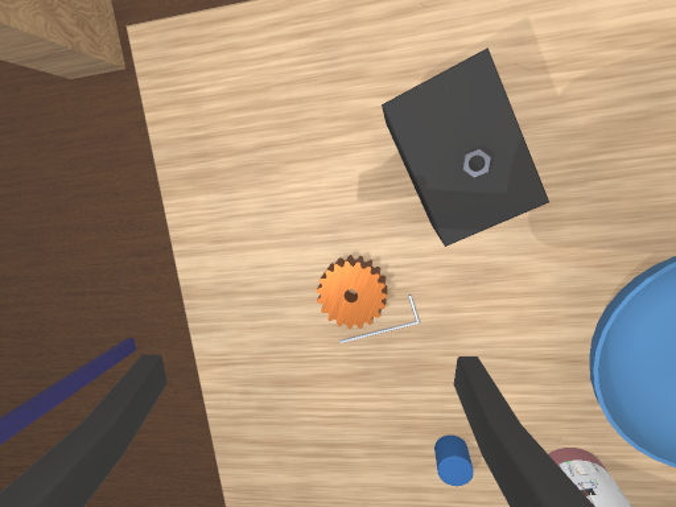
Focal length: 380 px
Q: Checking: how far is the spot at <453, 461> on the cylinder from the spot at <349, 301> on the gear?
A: Approx. 6.4in.
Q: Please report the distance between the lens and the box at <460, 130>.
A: Approx. 8in.
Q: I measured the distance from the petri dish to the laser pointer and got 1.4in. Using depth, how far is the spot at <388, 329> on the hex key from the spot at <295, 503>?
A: Approx. 8.6in.
